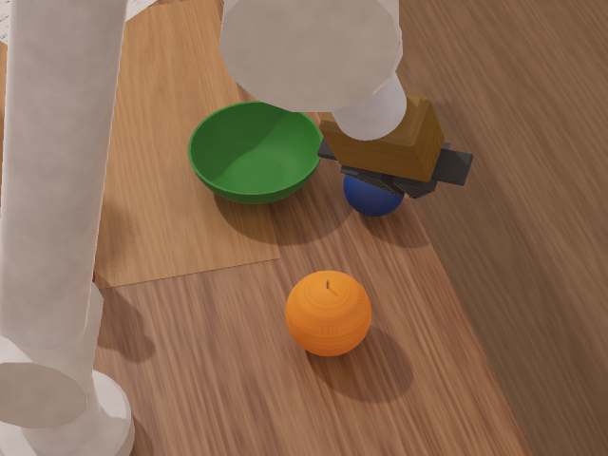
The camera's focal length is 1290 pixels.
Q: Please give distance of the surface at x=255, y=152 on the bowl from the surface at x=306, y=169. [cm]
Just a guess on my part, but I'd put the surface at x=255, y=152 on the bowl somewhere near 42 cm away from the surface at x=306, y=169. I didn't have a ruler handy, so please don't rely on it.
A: About 7.2 cm, straight-line.
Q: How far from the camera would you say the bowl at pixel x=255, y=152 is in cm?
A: 144.8 cm, roughly.
